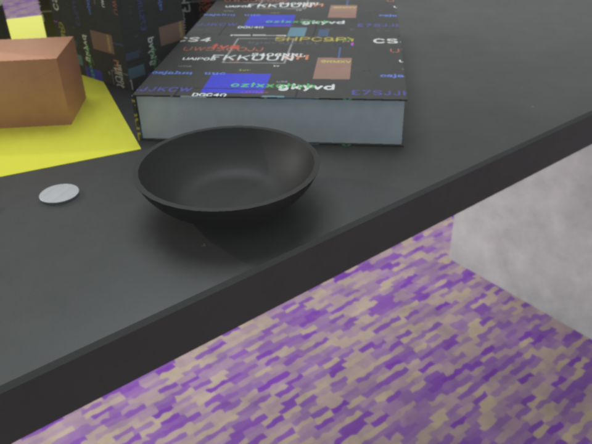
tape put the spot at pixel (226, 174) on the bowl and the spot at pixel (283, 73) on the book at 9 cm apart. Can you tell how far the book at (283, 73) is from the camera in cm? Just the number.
37.6
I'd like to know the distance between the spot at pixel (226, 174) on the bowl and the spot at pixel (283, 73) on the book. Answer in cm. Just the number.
9
